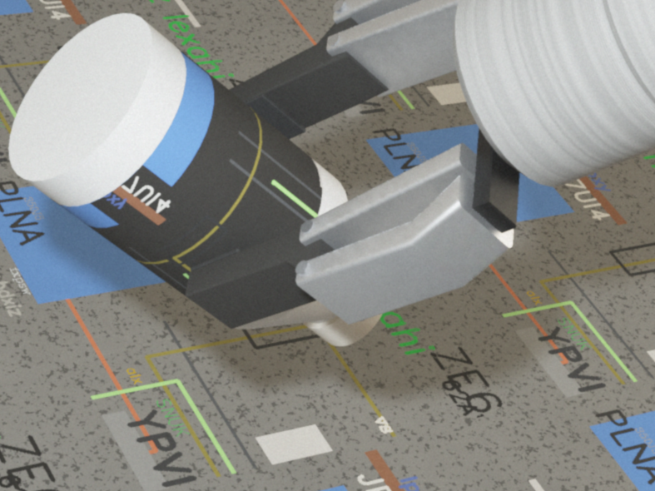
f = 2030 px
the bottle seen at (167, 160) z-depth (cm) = 61.5
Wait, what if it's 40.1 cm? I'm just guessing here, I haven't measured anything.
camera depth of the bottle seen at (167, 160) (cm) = 61.5
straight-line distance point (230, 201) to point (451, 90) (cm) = 52.1
